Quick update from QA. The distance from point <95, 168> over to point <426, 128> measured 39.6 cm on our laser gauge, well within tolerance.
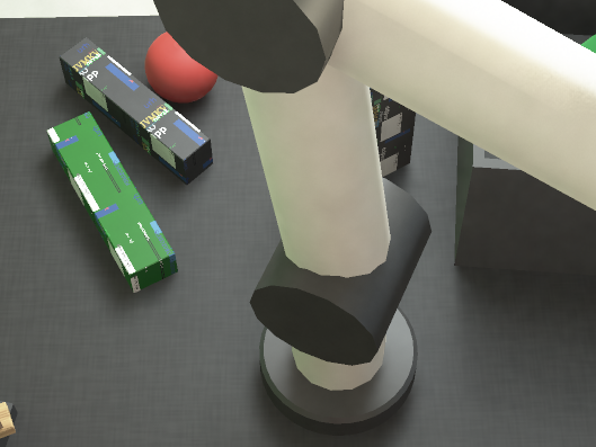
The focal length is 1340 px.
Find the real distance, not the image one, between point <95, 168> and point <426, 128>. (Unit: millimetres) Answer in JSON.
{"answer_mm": 396}
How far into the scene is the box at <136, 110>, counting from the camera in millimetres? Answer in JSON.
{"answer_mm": 1554}
